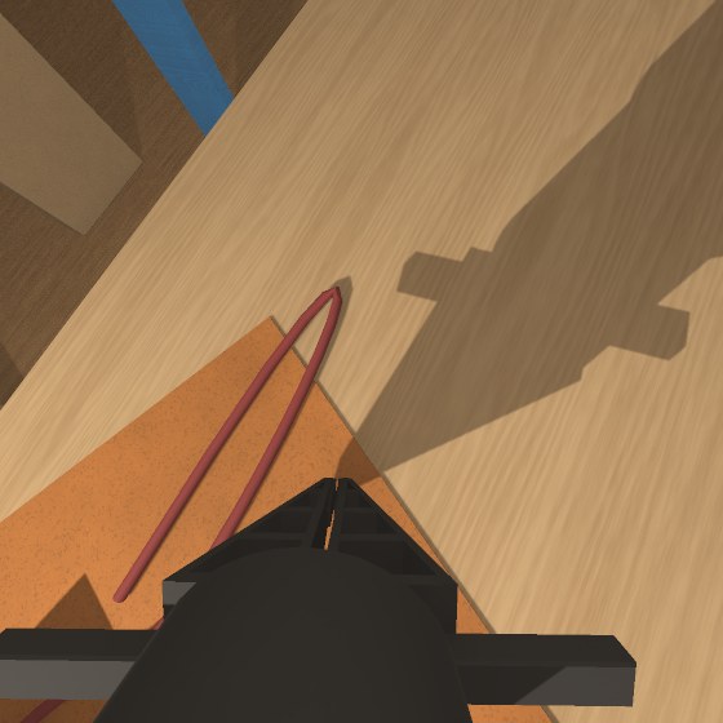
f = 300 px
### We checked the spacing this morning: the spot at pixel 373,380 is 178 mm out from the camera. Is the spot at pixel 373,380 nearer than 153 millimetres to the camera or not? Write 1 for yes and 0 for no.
0

